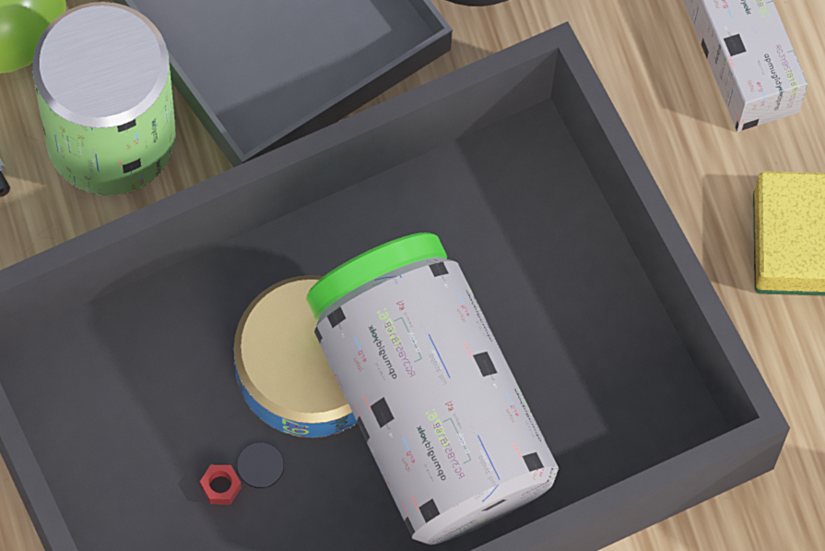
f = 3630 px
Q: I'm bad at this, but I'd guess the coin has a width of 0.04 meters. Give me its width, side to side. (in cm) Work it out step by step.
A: Distance from the camera ≈ 198.7 cm
Edges: (237, 465), (283, 465)
Size in the image = 283 - 237 = 46 px
True size = distance from the camera * size in the image / focal length = 198.7 * 46 / 3630 = 2.5 cm
